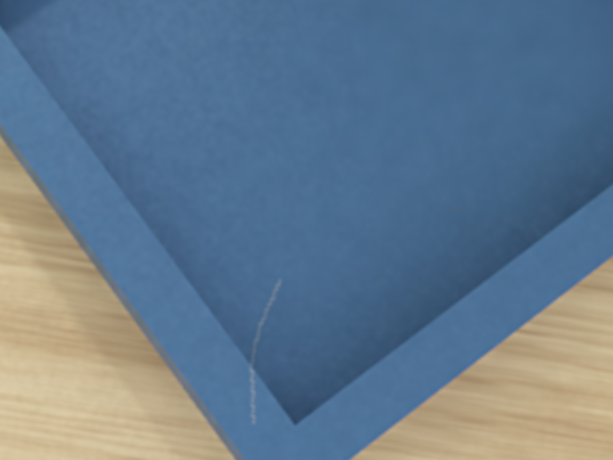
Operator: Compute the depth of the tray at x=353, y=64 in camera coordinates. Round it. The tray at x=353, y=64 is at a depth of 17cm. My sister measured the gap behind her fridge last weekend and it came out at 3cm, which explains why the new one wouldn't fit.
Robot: 17cm
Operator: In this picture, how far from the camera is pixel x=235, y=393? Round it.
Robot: 15cm
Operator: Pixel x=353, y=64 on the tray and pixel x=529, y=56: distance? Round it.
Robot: 2cm
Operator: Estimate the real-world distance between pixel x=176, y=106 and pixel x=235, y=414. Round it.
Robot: 4cm
